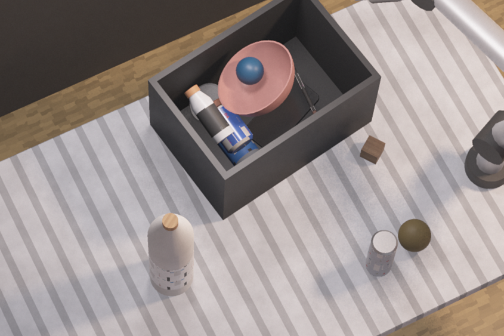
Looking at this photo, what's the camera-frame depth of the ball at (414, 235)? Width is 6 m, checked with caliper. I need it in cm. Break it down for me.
6 m can't be right, so I'll go by the picture.
True size ≈ 6.5 cm
Edge pixels: (398, 235), (430, 235)
Size in pixels = 430 − 398 = 32 px
Focal length ≈ 1910 px
Distance from the camera = focal length × true size / size in pixels = 1910 × 6.5 / 32 = 388.0 cm
